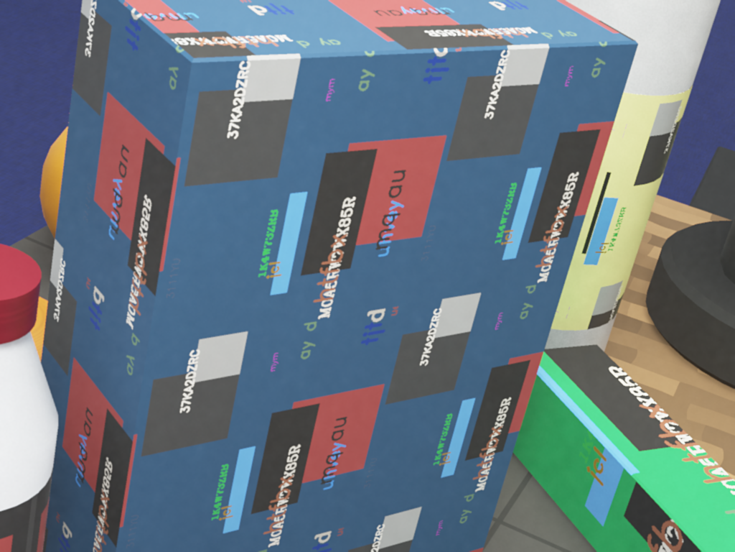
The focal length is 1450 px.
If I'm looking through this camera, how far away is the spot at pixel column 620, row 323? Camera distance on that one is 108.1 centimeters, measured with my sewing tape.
Based on your figure, 108.1 centimeters.

